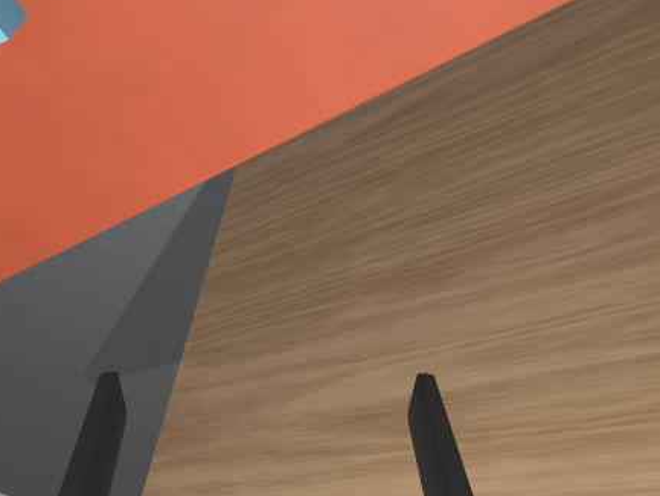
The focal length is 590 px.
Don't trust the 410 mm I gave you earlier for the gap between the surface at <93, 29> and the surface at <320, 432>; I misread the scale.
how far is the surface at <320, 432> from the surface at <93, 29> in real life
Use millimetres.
Roughly 505 mm in a straight line.

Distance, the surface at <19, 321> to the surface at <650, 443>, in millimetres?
Estimated: 2356 mm.

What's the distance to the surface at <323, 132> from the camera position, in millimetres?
Depth: 1125 mm.

